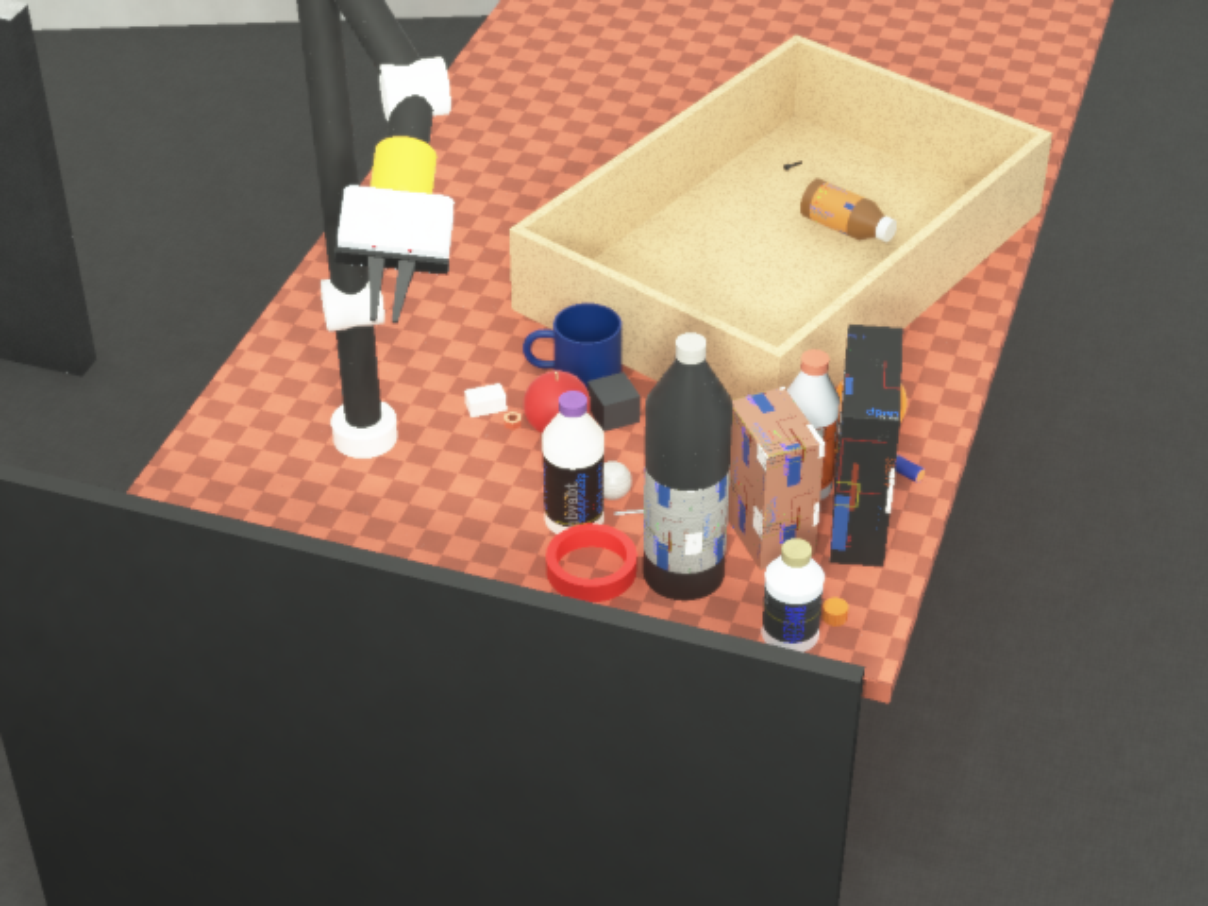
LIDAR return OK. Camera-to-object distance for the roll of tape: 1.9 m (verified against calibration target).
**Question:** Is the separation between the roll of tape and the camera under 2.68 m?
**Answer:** yes

